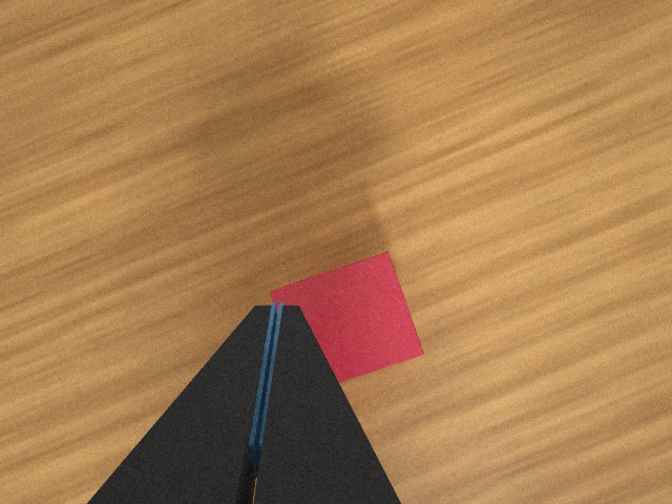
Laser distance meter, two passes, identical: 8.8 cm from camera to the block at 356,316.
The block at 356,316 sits 8.8 cm from the camera.
